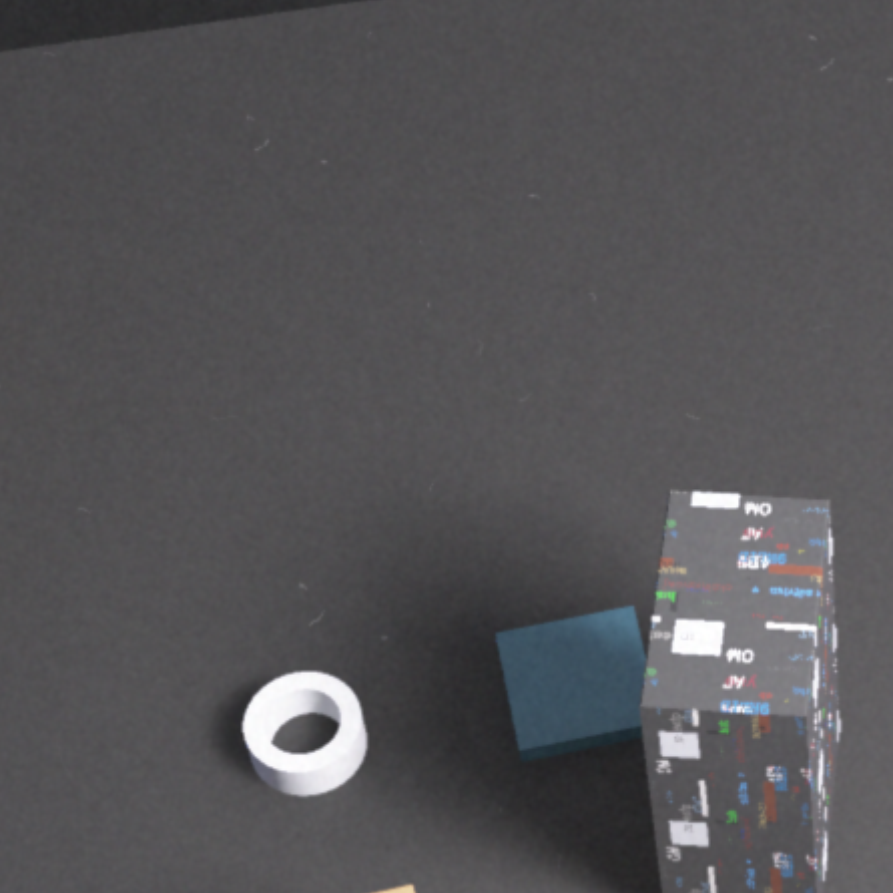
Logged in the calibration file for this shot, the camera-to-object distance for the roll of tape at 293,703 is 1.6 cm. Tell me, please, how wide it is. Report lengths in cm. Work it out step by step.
1.6 cm can't be right, so I'll go by the picture.
Depth: about 160.2 cm
Endpoints: (250, 746), (361, 720)
Apparent size = sqrt((361 - 250)^2 + (746 - 720)^2) = 114 px
Focal length: about 3900 px
Actual size = depth * apparent size / focal length = 160.2 * 114 / 3900 = 4.7 cm
